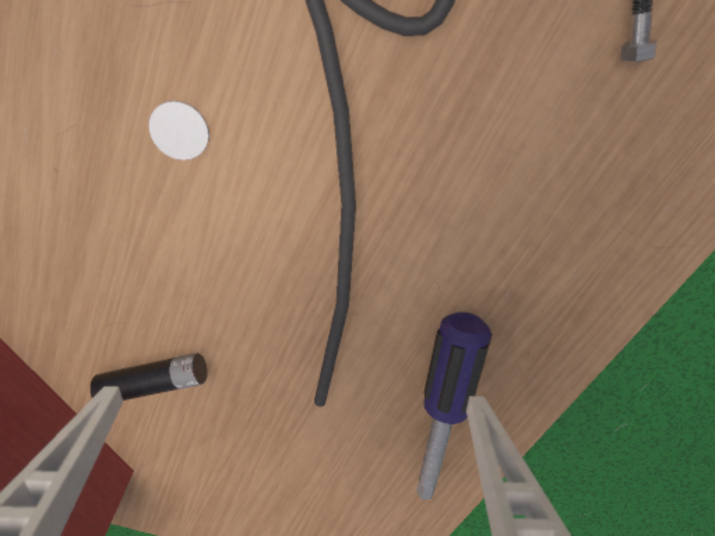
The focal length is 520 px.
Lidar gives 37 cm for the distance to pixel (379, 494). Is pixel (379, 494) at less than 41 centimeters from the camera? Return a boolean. True
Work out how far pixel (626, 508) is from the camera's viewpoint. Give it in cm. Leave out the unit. 37.7
